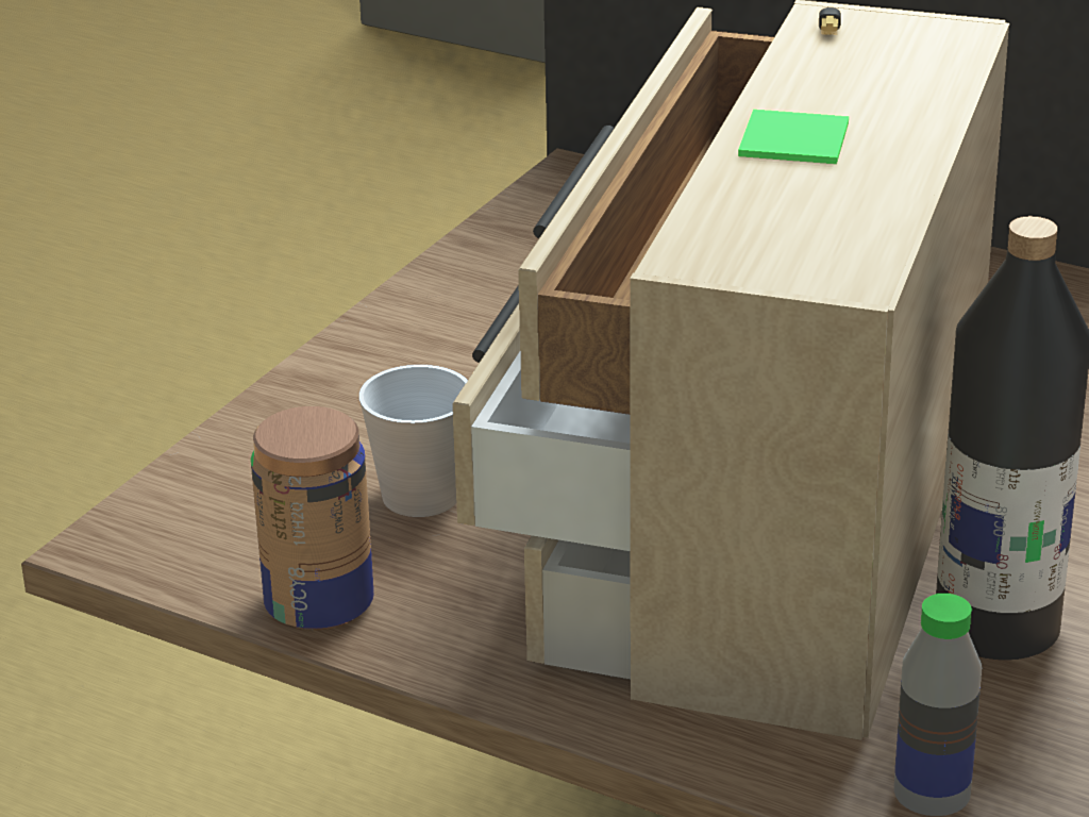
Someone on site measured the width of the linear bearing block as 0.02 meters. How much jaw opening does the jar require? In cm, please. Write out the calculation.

Distance from the camera ≈ 174.3 cm
Edges: (257, 521), (368, 514)
Apparent size = √((368 − 257)² + (521 − 514)²) = 111 px
Focal length ≈ 2520 px
Real size = distance from the camera × apparent size ÷ focal length = 174.3 × 111 ÷ 2520 = 7.7 cm
